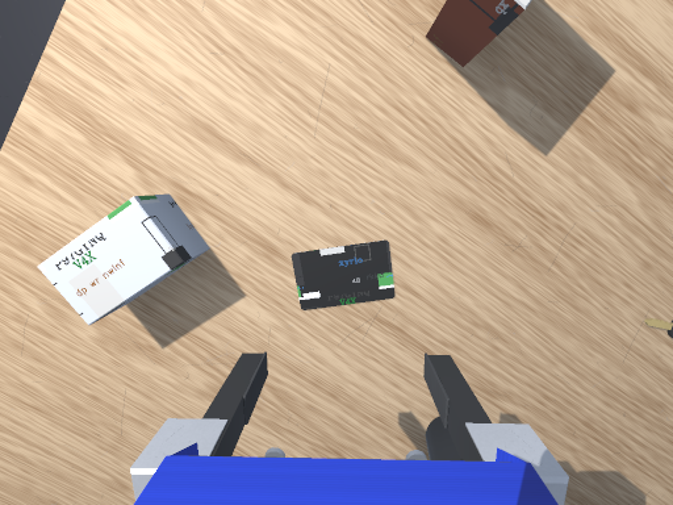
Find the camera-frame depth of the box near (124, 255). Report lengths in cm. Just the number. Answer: 22.5
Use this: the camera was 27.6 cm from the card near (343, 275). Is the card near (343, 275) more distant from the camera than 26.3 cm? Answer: Yes
